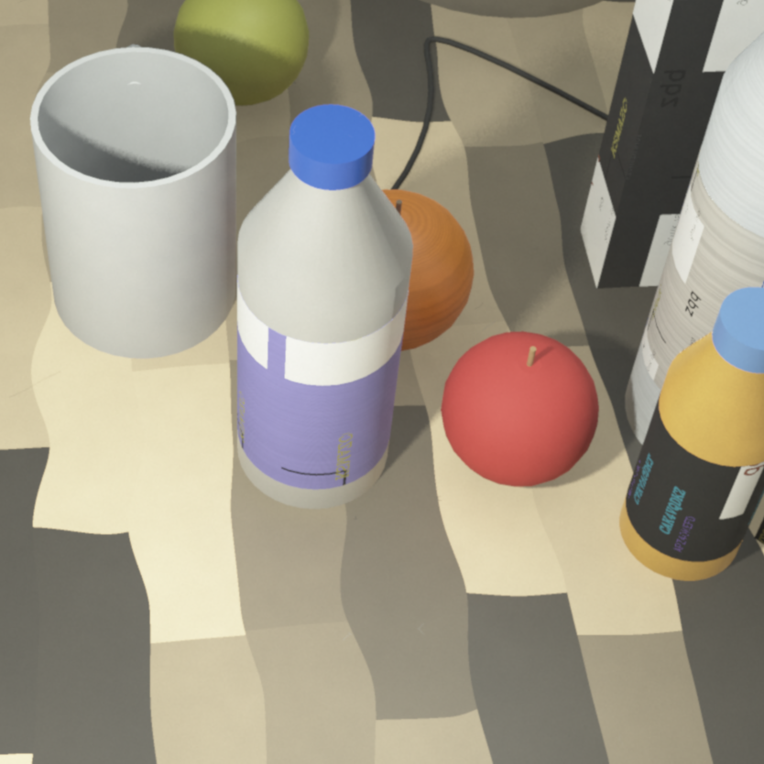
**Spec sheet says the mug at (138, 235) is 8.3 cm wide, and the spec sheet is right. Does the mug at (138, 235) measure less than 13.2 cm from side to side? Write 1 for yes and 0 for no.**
1

